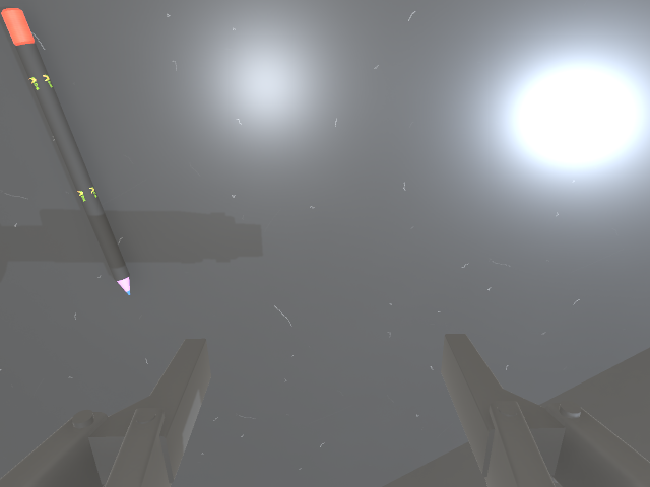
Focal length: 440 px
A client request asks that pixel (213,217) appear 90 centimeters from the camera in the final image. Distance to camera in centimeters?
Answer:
22.3 centimetres.
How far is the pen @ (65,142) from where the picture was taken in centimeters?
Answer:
20 centimetres.
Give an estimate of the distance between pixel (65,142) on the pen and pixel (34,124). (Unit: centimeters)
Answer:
2 centimetres.
